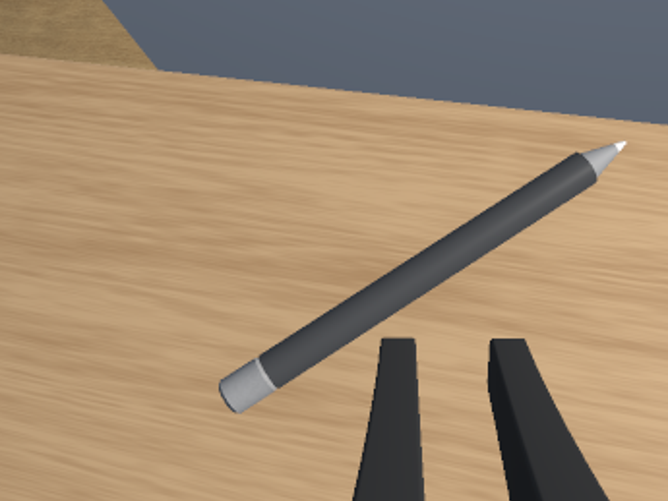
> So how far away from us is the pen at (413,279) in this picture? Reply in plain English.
Roughly 17.4 cm.
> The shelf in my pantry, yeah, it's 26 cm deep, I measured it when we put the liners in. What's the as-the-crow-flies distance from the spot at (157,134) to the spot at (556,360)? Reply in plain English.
roughly 13.6 cm
